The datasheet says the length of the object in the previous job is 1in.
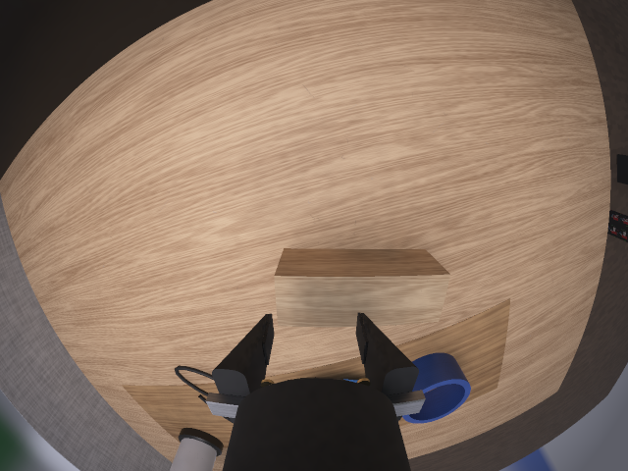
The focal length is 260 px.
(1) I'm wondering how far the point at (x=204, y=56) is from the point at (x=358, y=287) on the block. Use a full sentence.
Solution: As the crow flies, the point at (x=358, y=287) on the block to the point at (x=204, y=56) is 9.5in.
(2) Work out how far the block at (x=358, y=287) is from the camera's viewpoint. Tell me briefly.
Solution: Measured from the camera, the block at (x=358, y=287) is 7.4in away.
